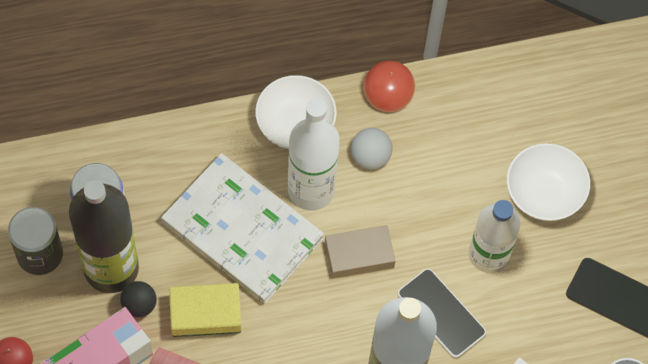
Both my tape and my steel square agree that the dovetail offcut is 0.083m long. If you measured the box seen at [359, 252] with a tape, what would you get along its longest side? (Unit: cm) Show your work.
Distance from the camera ~ 292.1 cm
Edges: (327, 257), (391, 246)
Span in pixels = sqrt((391 - 327)**2 + (257 - 246)**2) = 65 px
Focal length ~ 1860 px
Real span = distance from the camera * span in pixels / focal length = 292.1 * 65 / 1860 = 10.2 cm
